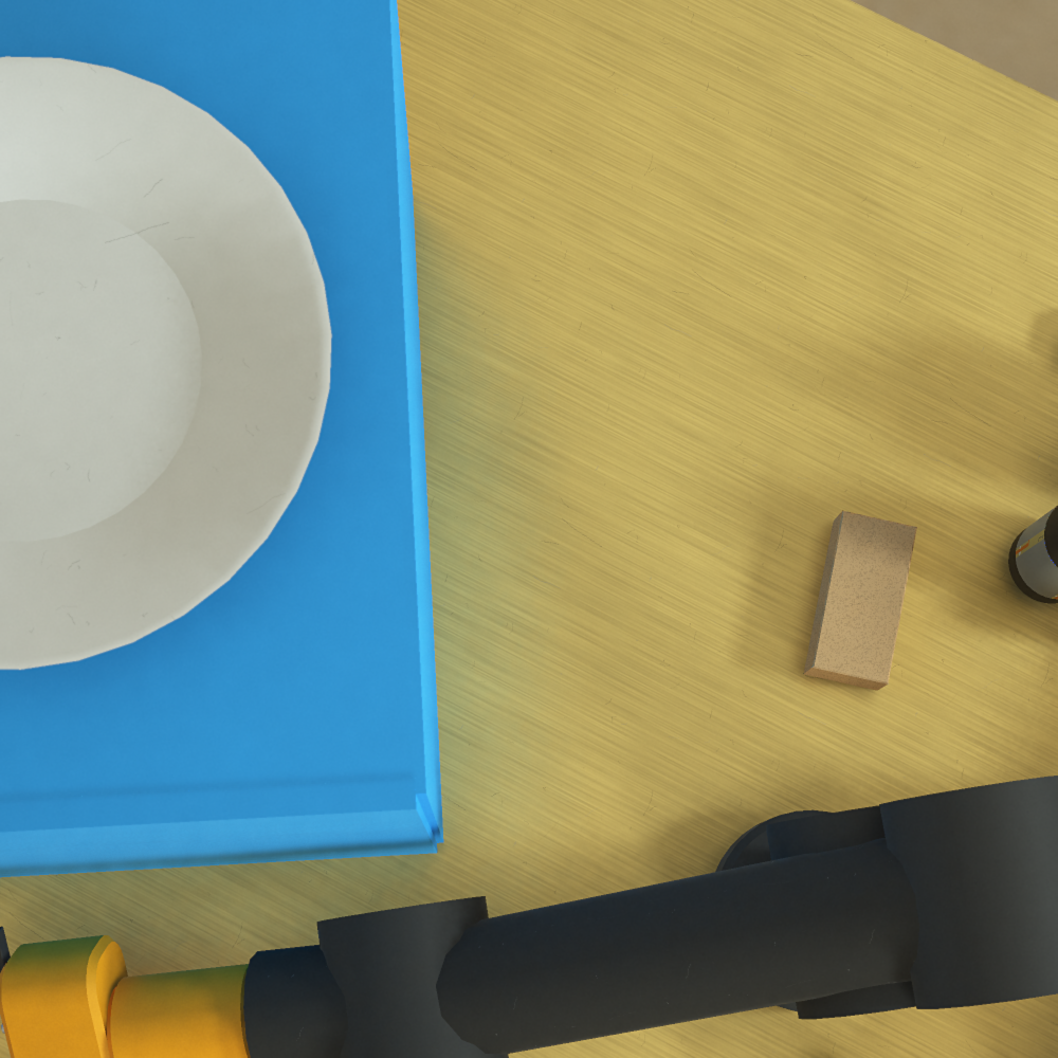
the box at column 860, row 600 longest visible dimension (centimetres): 8.7
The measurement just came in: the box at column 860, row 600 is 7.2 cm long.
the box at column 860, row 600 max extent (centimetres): 7.2
